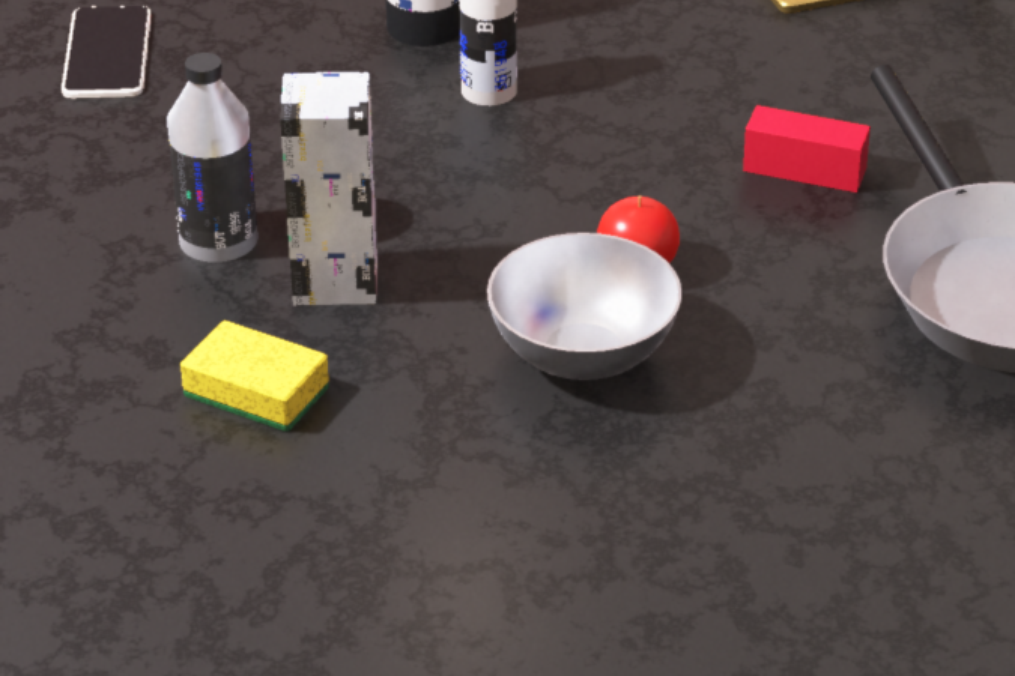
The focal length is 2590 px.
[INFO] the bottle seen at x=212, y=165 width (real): 0.07 metres
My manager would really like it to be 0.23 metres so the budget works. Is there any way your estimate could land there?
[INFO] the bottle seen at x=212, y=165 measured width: 0.07 metres
